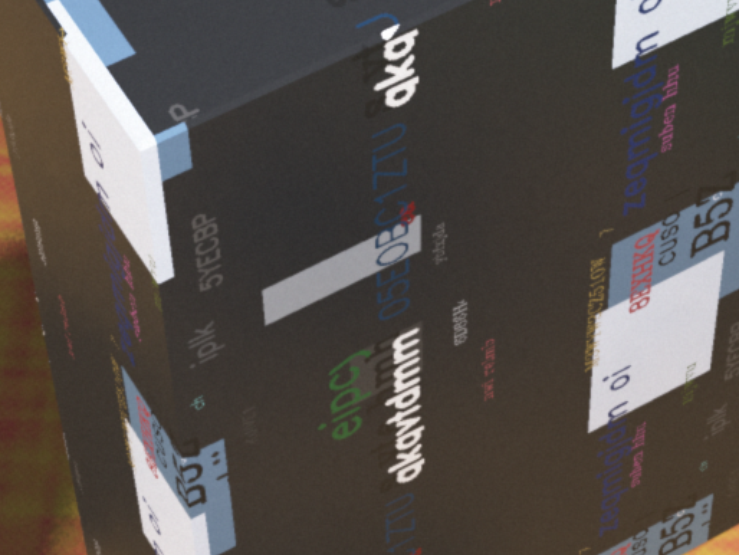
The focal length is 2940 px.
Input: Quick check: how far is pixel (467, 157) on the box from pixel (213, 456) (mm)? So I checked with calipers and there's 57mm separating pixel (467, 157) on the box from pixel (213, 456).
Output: The stated value is 57mm.
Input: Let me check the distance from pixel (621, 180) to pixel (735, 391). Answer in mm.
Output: Straight line: 78mm.
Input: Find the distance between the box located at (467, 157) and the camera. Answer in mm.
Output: It's 387mm away.
